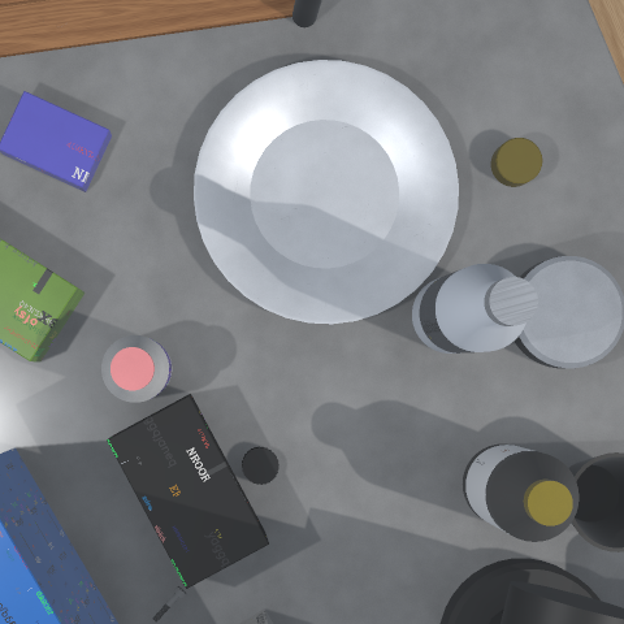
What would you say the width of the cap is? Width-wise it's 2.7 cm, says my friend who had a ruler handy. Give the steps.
True size = 2.7 cm (your figure)
Answer: 2.7 cm
